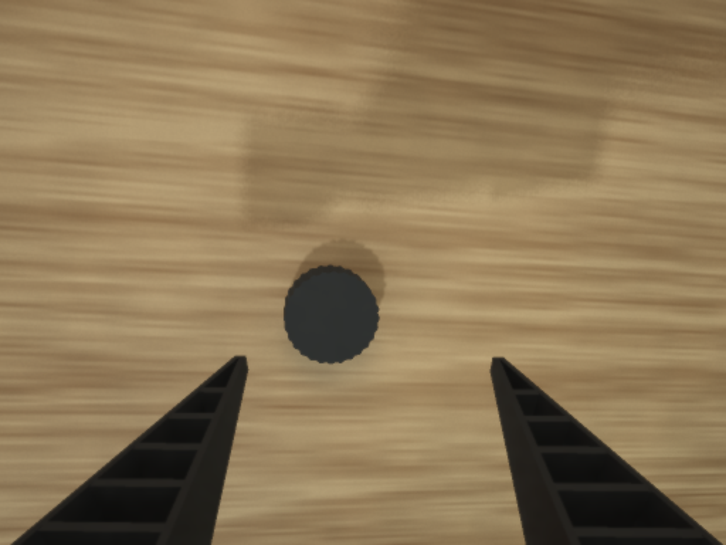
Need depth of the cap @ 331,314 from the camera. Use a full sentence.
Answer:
The camera is separated from the cap @ 331,314 by 18.5 cm.
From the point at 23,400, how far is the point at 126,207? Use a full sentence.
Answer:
Going straight from the point at 23,400 to the point at 126,207 covers 8.4 cm.
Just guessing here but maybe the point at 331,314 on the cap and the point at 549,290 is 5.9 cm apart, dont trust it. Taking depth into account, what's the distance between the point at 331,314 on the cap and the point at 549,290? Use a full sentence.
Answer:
The straight-line distance between the point at 331,314 on the cap and the point at 549,290 is 9.6 cm.
